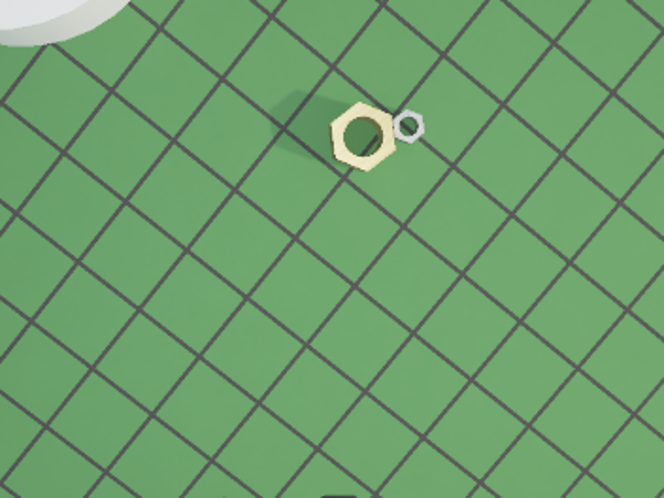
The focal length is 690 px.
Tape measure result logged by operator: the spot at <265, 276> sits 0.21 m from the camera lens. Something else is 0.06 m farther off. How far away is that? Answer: 0.27 m
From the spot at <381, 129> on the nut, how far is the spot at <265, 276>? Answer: 0.056 m
